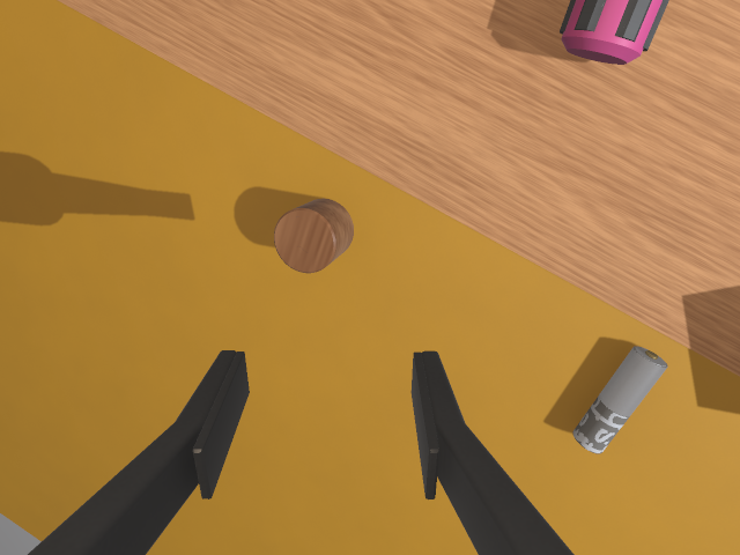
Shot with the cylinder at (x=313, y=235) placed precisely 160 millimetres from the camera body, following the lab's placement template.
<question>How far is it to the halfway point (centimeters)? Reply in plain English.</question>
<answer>It works out to 8 cm.</answer>
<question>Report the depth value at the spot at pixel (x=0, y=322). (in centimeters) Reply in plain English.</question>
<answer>24.9 cm from the camera.</answer>
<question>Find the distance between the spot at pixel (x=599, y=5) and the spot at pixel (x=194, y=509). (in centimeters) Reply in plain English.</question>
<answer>Straight line: 28.2 cm.</answer>
